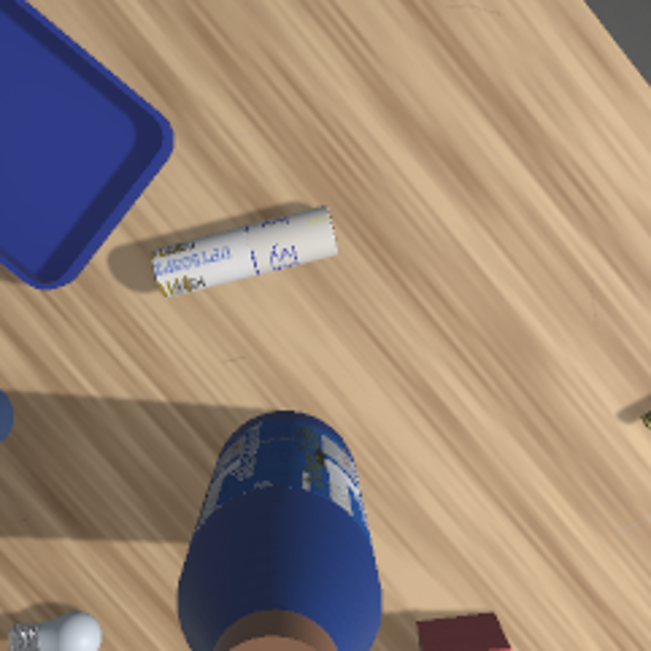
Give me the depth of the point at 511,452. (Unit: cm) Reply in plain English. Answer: The range from the camera to the point at 511,452 is 35.3 centimeters.
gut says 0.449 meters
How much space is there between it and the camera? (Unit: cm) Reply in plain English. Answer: The z-distance from the camera to the point at 511,452 is 35.3 centimeters.
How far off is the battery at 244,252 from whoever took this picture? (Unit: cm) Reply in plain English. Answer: The z-distance from the camera to the battery at 244,252 is 32.2 centimeters.
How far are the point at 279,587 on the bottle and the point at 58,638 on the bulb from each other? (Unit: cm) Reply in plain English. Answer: The 3D distance between the point at 279,587 on the bottle and the point at 58,638 on the bulb comes to 16.6 centimeters.
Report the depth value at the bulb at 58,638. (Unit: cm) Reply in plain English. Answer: Measured from the camera, the bulb at 58,638 is 33.8 centimeters away.
